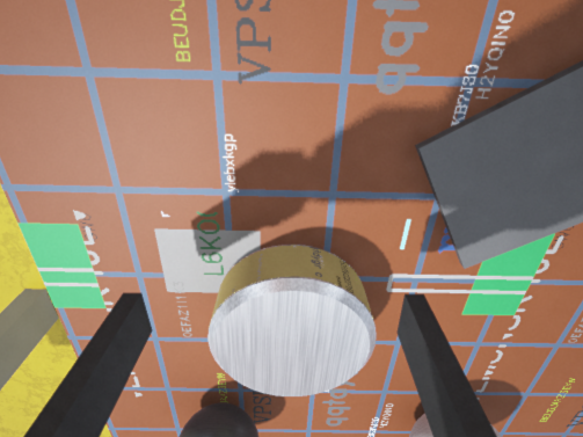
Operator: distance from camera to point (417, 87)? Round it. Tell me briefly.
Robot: Around 5 inches.
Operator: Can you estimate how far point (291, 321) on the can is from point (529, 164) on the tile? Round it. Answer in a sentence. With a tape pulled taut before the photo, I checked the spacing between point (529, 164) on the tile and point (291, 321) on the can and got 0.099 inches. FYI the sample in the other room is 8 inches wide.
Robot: Roughly 5 inches. The 0.099 inches figure must have the wrong number or unit.
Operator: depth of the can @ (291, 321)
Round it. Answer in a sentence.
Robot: The camera is 6 inches from the can @ (291, 321).
